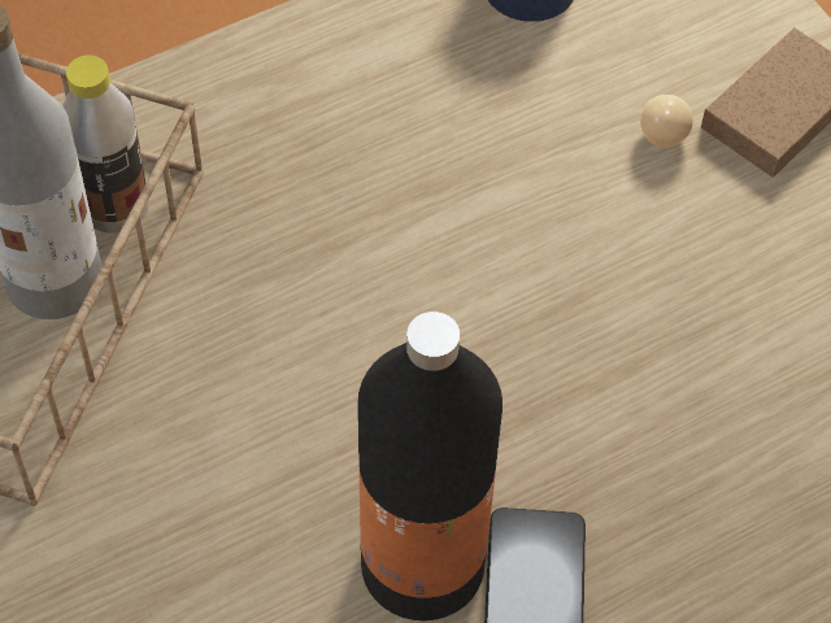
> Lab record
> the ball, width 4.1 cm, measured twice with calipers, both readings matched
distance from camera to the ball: 148.2 cm.
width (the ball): 4.1 cm.
